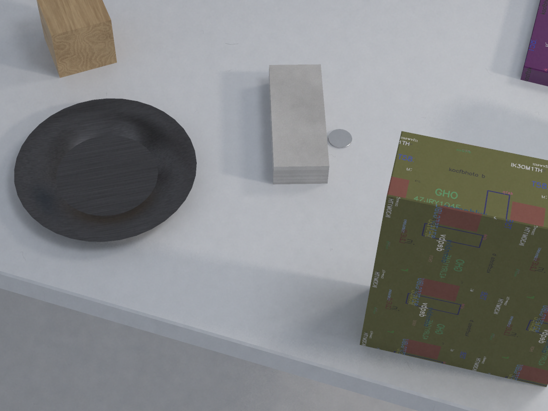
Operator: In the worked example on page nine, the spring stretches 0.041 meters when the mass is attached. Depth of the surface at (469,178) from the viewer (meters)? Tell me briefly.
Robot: About 0.737 meters.
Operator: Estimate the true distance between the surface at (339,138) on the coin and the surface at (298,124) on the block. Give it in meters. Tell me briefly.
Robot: roughly 0.048 meters
